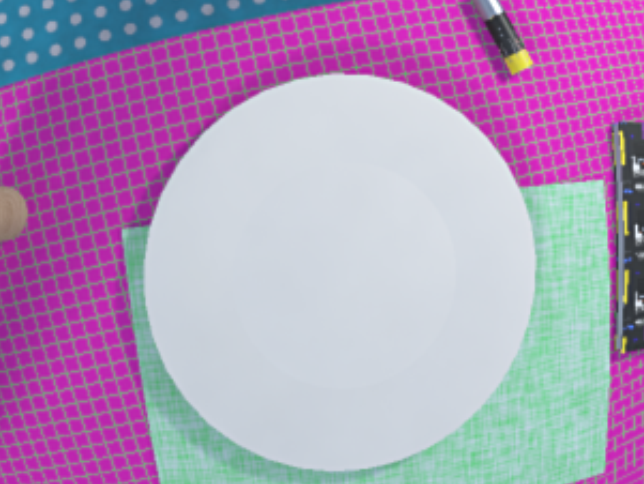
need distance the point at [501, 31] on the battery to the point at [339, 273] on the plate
About 20.7 cm.
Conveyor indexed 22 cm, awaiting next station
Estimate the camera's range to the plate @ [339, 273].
38.6 cm, roughly.
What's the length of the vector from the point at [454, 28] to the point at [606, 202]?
Somewhere around 17.9 cm.
